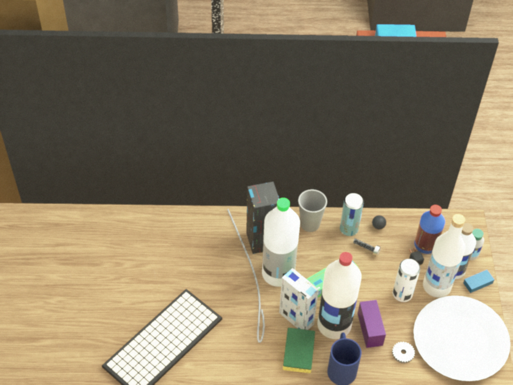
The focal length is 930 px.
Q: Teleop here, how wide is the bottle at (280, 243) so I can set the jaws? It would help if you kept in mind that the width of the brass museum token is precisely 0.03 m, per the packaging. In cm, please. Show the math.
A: Depth ~ 233.1 cm
Edges: (263, 240), (297, 243)
Span in pixels = sqrt((297 - 263)**2 + (243 - 240)**2) = 34 px
Real span = depth * span in pixels / focal length = 233.1 * 34 / 930 = 8.5 cm
